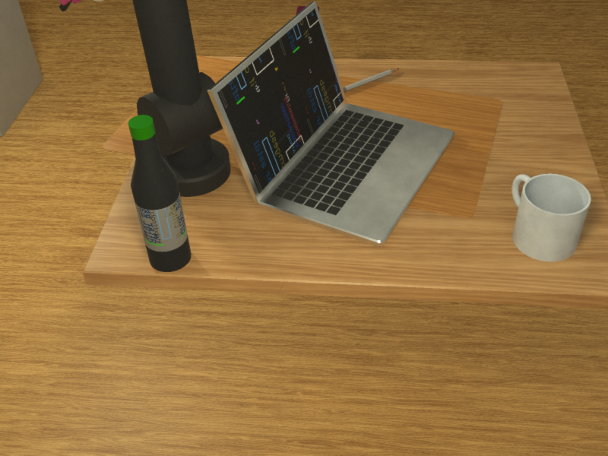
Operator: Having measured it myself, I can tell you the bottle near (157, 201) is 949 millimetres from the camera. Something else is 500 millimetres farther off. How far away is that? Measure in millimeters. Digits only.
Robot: 1449
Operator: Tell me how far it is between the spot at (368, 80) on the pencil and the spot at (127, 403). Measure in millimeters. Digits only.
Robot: 1043
